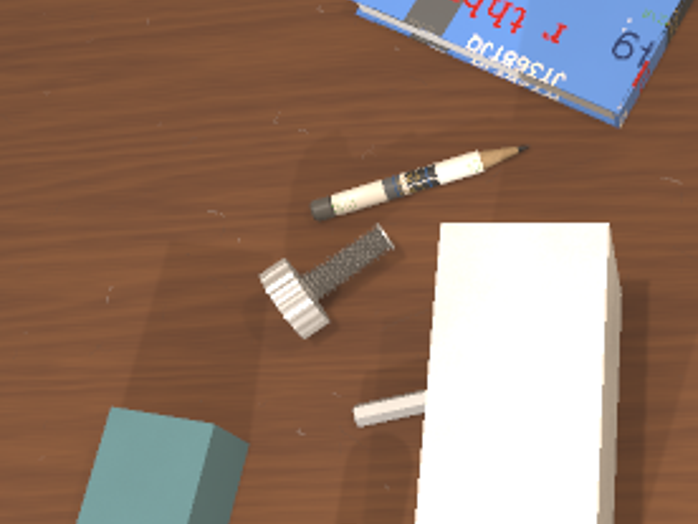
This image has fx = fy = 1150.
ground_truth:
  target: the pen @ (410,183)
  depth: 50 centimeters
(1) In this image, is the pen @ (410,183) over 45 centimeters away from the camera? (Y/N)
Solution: Y
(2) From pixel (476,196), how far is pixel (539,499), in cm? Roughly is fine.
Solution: 17 centimeters
